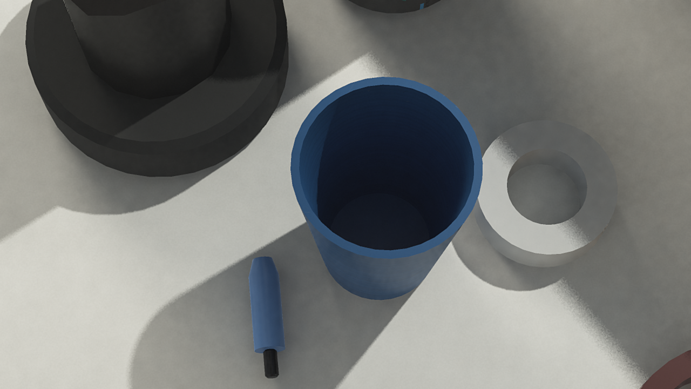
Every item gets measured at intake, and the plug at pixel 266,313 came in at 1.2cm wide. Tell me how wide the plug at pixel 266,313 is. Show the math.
Physical span = 1.2 cm (from the question)
Answer: 1.2 cm
